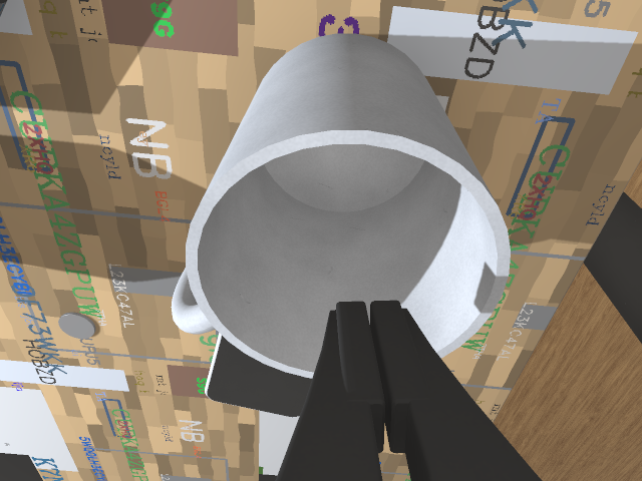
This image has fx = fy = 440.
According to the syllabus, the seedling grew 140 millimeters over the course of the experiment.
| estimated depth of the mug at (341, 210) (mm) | 207 |
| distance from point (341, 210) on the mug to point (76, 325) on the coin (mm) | 178 |
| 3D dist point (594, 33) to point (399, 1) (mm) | 74 |
